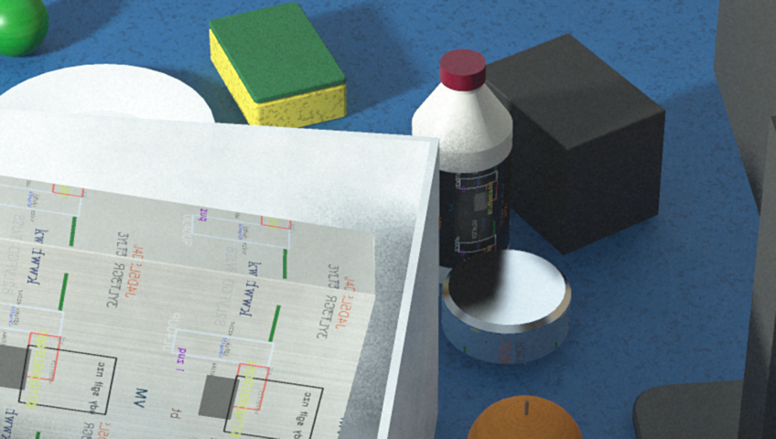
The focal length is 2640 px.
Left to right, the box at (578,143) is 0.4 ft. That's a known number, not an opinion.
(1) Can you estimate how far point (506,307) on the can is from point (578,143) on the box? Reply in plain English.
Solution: It comes to 0.5 ft.
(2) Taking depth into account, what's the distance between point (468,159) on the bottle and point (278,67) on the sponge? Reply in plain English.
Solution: It comes to 0.9 ft.
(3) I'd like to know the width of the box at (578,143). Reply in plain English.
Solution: 0.4 ft, as you mentioned.
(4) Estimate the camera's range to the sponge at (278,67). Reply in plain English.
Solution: That's 6.9 ft.
